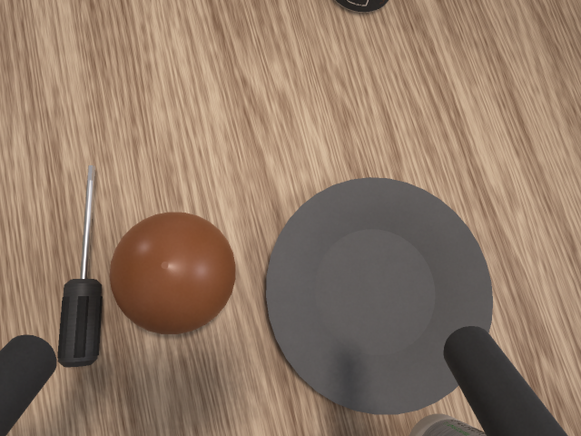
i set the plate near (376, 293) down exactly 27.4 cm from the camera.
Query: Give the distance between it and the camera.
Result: 27.4 cm.
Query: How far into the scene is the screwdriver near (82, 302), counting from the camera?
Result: About 23.6 cm.
